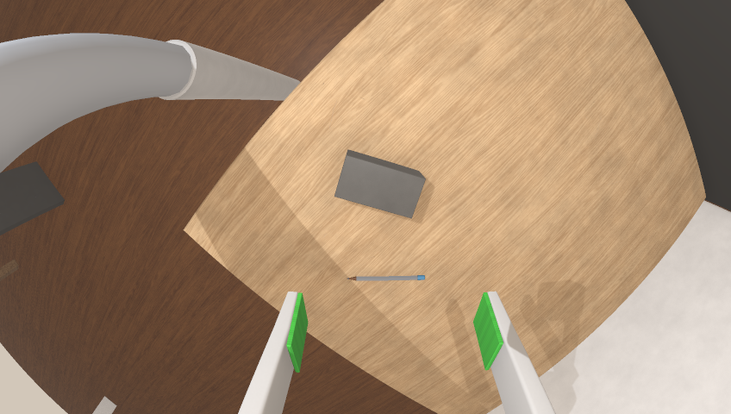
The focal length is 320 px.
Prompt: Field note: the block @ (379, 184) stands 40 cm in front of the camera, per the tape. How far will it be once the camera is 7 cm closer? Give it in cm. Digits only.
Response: 33

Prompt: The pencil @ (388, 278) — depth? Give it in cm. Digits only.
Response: 49

